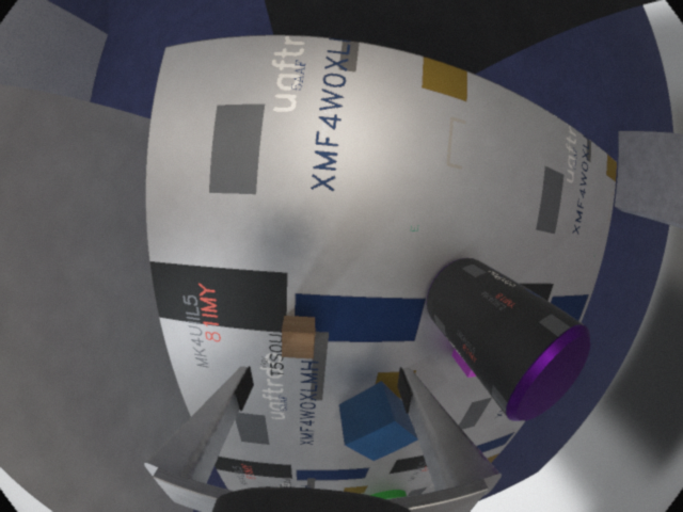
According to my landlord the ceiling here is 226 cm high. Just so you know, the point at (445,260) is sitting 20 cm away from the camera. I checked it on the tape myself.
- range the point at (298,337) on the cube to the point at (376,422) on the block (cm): 11
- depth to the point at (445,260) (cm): 20
